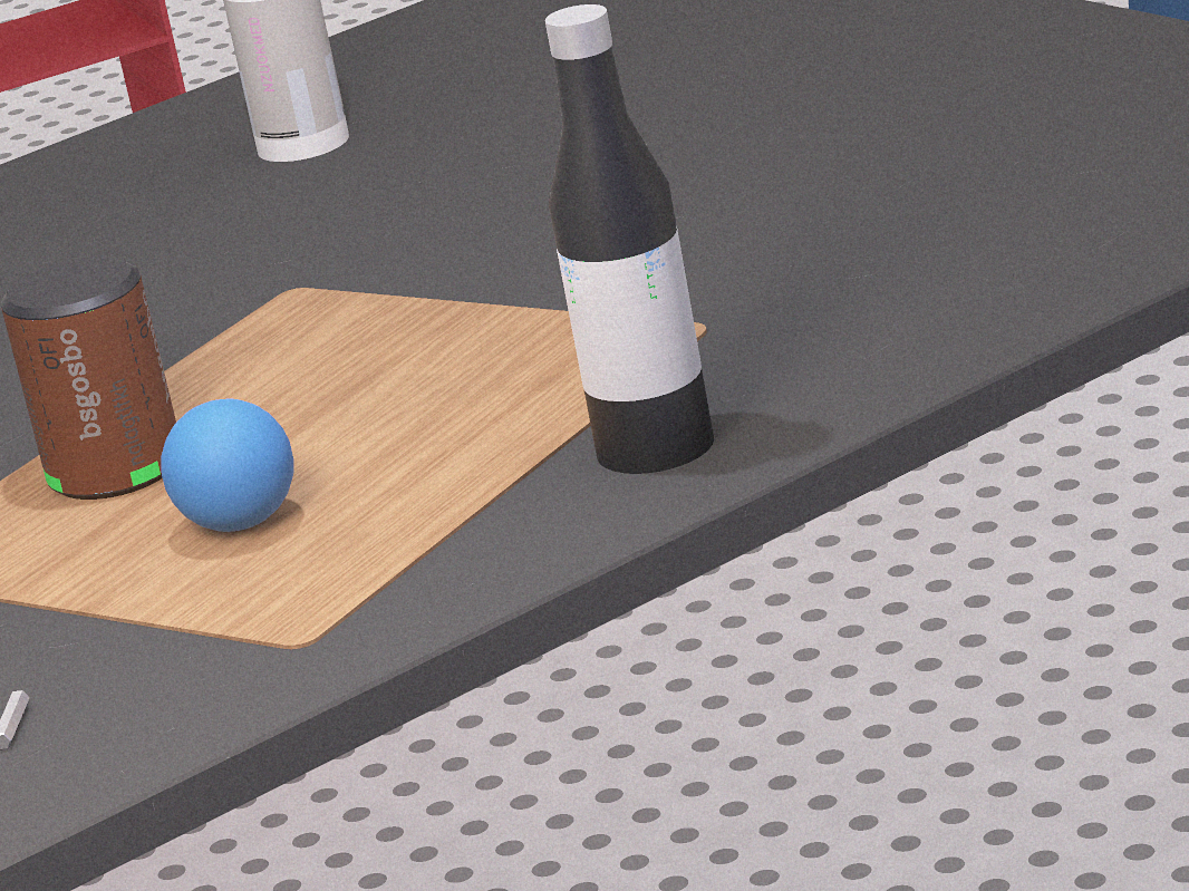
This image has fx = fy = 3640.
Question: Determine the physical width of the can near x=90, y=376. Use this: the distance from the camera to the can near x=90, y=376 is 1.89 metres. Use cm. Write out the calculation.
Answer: Depth ≈ 189.0 cm (given)
Endpoints: (24, 395), (160, 361)
Span in pixels = √((160 - 24)² + (395 - 361)²) = 140 px
Actual span = depth · span in pixels / focal length = 189.0 · 140 / 3640 = 7.3 cm
